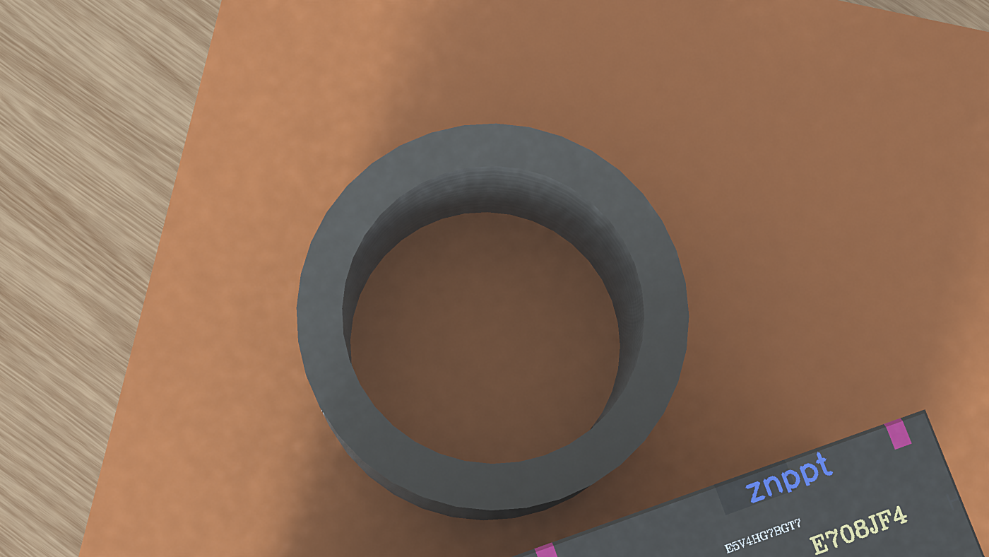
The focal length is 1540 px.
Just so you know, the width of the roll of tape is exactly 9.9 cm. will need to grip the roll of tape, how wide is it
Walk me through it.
Actual size ≈ 9.9 cm (from the question)
There's nothing to calculate: the width is 9.9 cm.
